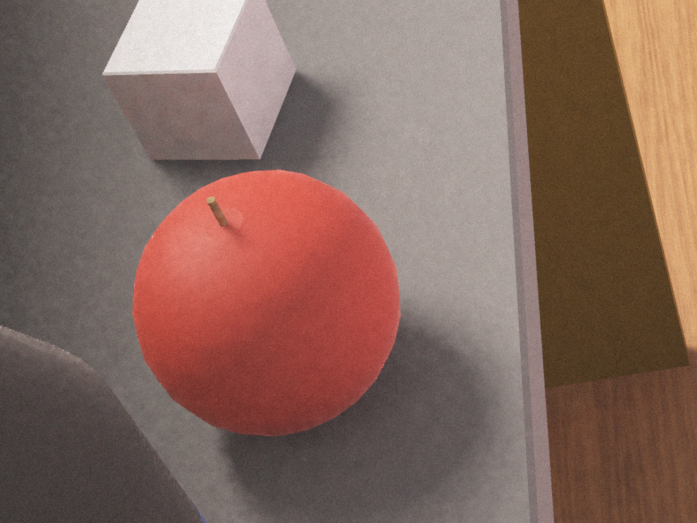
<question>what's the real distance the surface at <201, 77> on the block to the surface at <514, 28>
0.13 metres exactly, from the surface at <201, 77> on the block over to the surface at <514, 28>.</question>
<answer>I get 0.13 metres.</answer>
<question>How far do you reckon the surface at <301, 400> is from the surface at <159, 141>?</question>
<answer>Straight line: 0.164 metres.</answer>
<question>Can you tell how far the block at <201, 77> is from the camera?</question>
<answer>0.539 metres.</answer>
